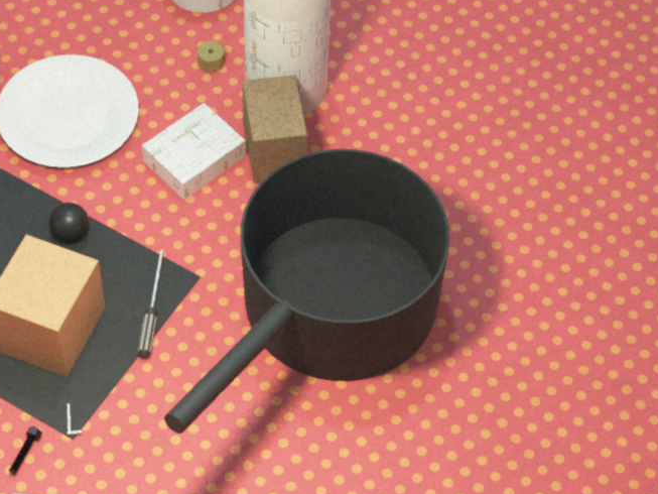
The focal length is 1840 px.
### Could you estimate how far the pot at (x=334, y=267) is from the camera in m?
about 1.86 m

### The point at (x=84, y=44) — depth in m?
about 2.01 m

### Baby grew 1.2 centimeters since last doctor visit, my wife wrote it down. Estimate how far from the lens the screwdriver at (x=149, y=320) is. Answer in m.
about 1.81 m

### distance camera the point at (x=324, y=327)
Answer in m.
about 1.7 m

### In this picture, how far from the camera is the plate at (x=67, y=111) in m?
about 1.96 m

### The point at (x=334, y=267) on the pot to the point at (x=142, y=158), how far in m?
about 0.24 m

